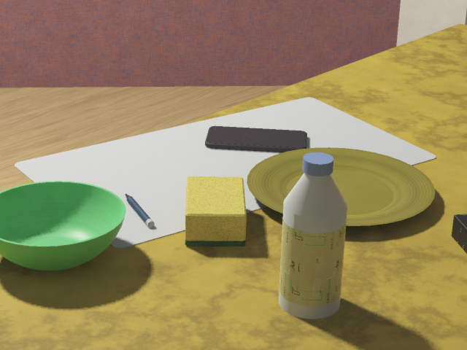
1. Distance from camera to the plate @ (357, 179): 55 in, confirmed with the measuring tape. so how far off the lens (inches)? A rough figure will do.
55 in
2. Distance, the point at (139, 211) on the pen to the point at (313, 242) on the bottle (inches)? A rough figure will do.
12 in
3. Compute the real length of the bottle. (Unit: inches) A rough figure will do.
7 in
